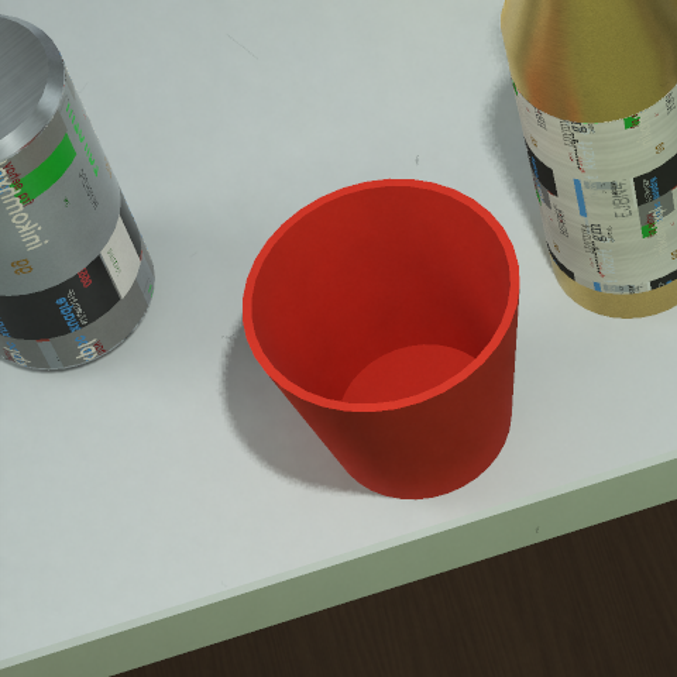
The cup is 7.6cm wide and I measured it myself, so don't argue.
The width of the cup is 7.6cm.
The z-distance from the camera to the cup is 75.9cm.
